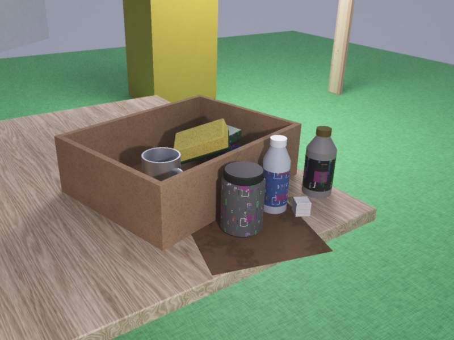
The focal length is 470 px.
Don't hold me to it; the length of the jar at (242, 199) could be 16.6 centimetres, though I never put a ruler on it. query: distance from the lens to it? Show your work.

Actual size ≈ 13.0 cm
Opposite edges: (241, 237), (244, 161)
Size in the image = √((244 − 241)² + (237 − 161)²) = 76 px
Distance from the camera = focal length × actual size / size in the image = 470 × 13.0 / 76 = 80.4 cm
